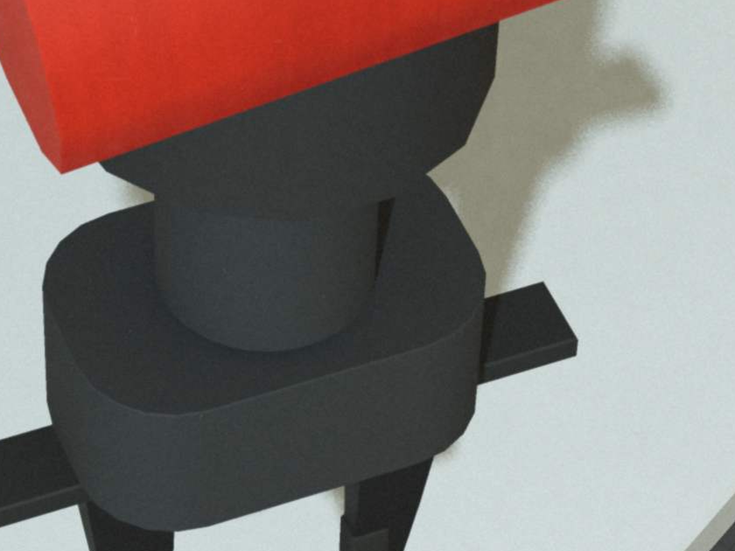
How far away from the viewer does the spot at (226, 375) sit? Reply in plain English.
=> Roughly 77.2 cm.
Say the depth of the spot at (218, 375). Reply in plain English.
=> 77.2 cm or so.
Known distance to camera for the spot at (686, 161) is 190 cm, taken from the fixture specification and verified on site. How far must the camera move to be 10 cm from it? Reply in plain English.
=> Going by the figure you gave, it's 180 cm.
